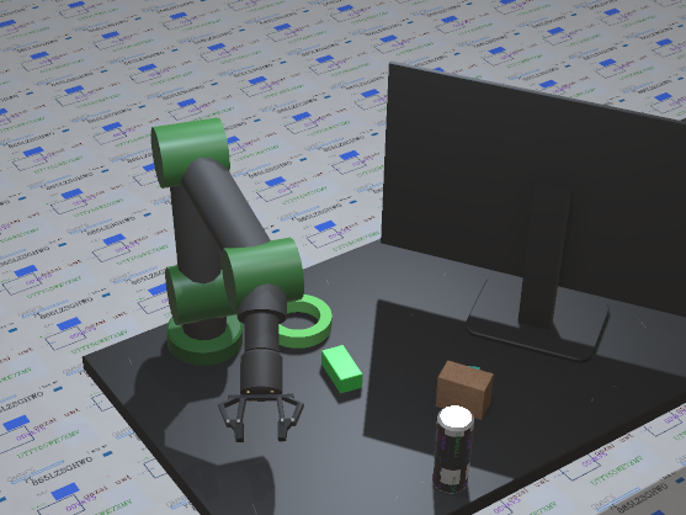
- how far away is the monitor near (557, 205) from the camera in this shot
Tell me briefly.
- Estimated at 2.27 m.
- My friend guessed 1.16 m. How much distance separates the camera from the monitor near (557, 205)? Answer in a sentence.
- It's about 2.27 m away.
